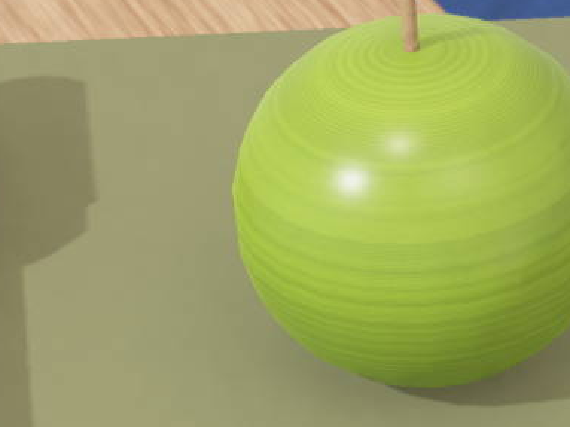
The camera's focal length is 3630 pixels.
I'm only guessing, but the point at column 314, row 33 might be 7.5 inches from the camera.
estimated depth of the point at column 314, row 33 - 26.8 inches
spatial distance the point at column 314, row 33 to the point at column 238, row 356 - 4.1 inches
